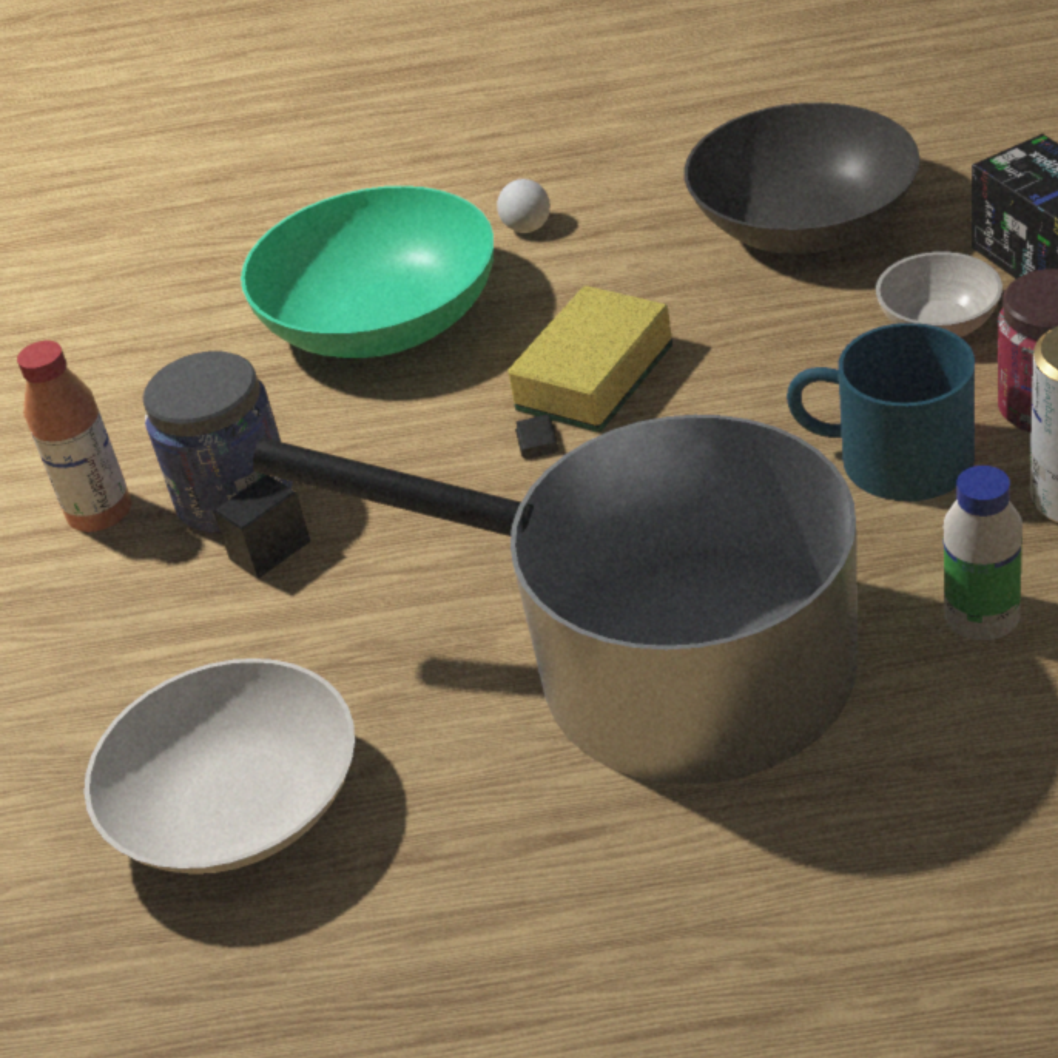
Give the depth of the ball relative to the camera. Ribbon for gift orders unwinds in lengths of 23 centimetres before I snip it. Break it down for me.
Actual size ≈ 4.2 cm
Endpoints: (505, 187), (542, 224)
Size in pixels = √((542 − 505)² + (224 − 187)²) = 52 px
Focal length ≈ 1960 px
Depth = focal length × actual size / size in pixels = 1960 × 4.2 / 52 = 158.3 cm
